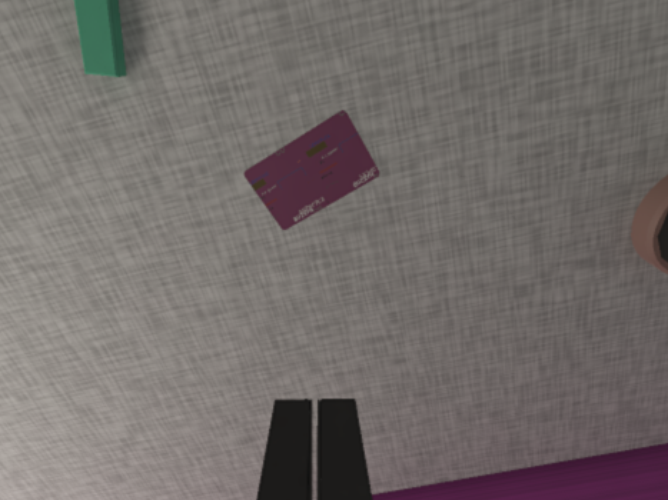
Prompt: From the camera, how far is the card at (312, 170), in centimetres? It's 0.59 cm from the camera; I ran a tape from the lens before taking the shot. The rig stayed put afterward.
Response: That 0.59 cm doesn't fit this picture. I'd estimate 30.5 cm.

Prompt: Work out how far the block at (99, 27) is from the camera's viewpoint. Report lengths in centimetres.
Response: 25 cm

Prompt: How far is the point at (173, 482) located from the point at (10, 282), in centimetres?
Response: 26.5 cm

